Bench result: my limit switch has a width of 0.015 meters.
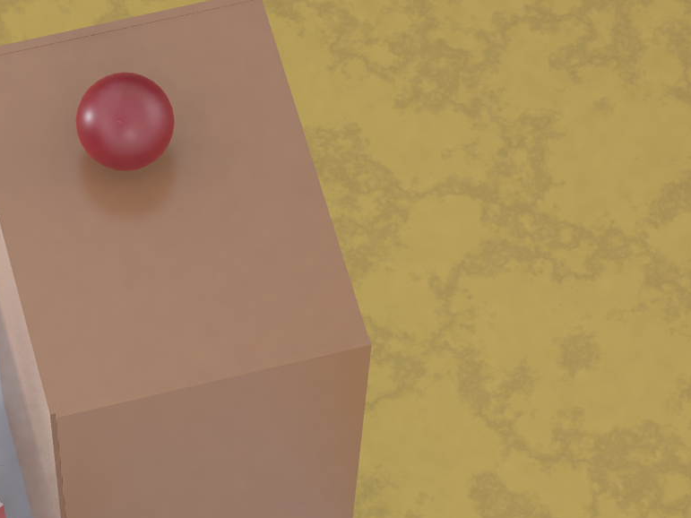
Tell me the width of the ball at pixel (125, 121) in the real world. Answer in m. 0.06
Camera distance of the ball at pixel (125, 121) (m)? 2.07
